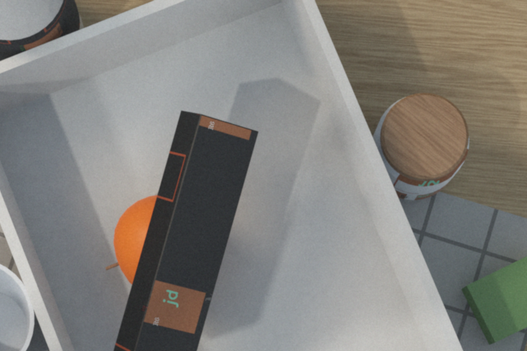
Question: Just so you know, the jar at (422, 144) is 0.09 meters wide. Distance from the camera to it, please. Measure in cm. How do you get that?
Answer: True size: about 9.0 cm, as given
Edges: (382, 161), (467, 126)
Apparent size = sqrt((467 - 382)^2 + (161 - 126)^2) = 92 px
Focal length: about 1750 px
Depth = focal length * true size / apparent size = 1750 * 9.0 / 92 = 171.2 cm
